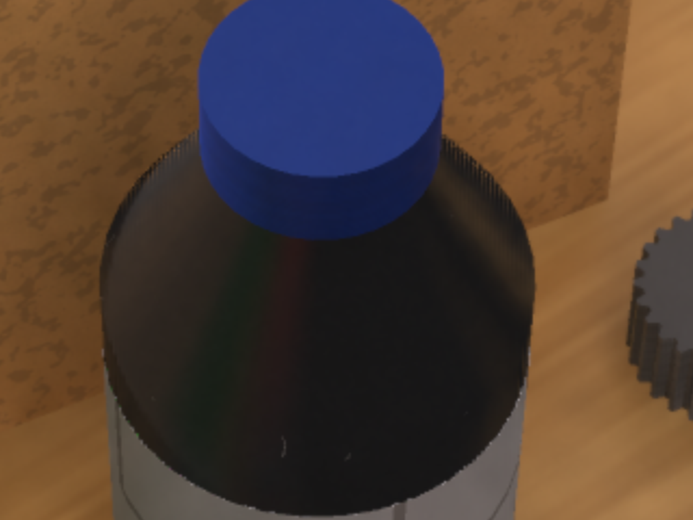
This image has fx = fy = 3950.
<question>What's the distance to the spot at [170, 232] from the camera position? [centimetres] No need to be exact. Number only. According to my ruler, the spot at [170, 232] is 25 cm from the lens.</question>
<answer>25</answer>
